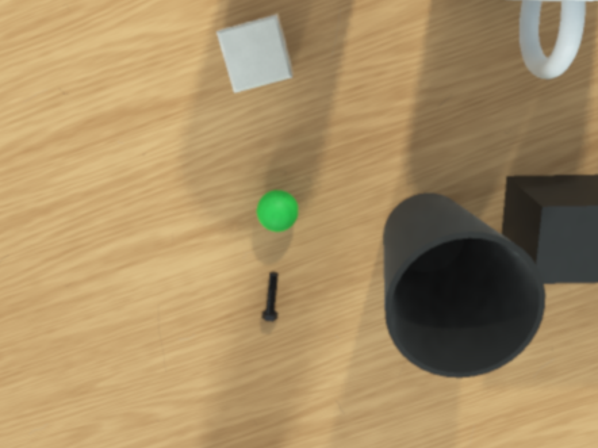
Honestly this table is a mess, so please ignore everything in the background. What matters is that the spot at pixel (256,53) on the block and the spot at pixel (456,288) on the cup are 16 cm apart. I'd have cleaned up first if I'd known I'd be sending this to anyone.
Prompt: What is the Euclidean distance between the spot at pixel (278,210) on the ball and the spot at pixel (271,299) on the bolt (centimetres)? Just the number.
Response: 6.1

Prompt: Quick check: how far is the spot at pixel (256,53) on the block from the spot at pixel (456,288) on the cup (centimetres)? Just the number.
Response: 16

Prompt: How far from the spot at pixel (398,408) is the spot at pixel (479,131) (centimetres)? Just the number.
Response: 17.6

